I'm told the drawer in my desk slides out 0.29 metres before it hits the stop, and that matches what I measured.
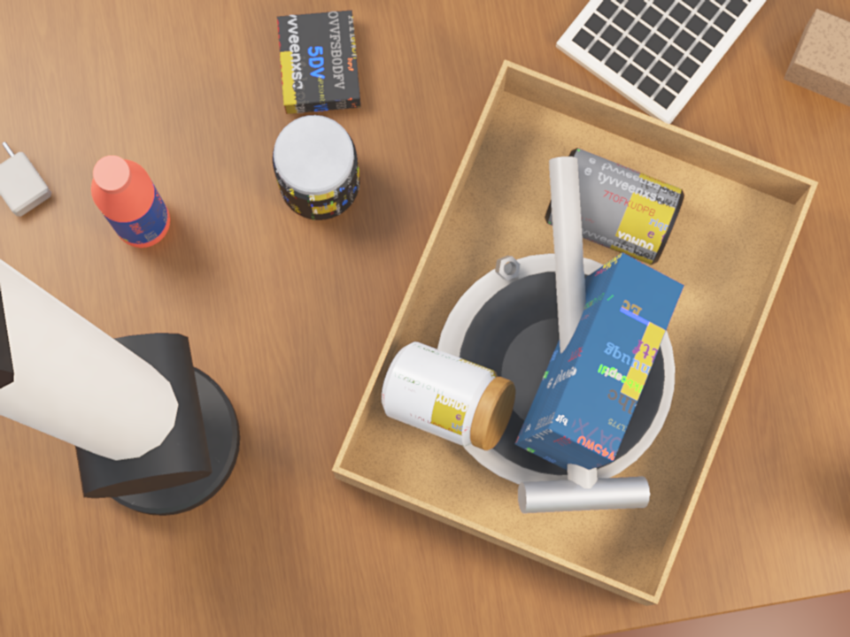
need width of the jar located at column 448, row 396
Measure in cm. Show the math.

Depth ≈ 152.6 cm
Opposite edges: (434, 433), (462, 359)
Apparent size = √((462 − 434)² + (433 − 359)²) = 79 px
Focal length ≈ 1770 px
Actual size = depth × apparent size / focal length = 152.6 × 79 / 1770 = 6.8 cm
